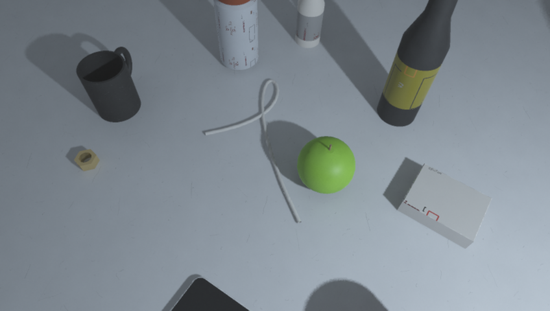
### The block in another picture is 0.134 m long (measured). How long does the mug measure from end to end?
around 0.102 m

